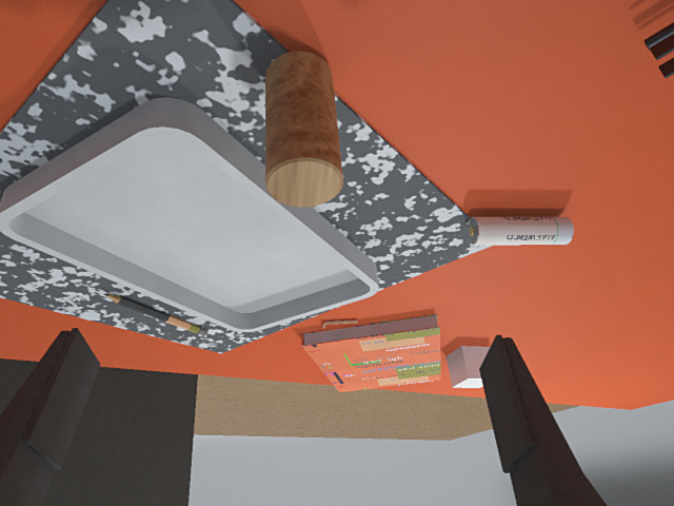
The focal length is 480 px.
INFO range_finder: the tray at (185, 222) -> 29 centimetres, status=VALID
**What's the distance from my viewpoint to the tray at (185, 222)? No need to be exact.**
It's 29 centimetres.

